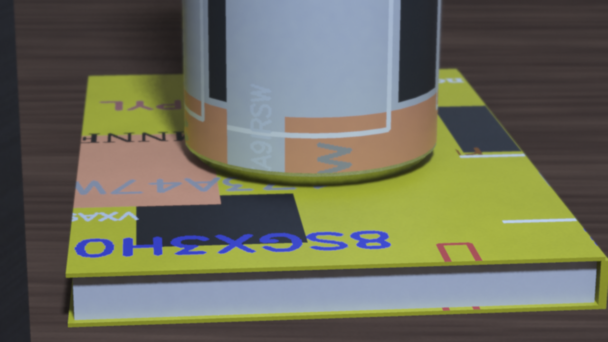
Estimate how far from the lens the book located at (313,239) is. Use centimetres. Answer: 40 cm
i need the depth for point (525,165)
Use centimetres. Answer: 46 cm
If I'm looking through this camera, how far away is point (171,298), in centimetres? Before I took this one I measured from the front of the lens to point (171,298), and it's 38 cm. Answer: 38 cm
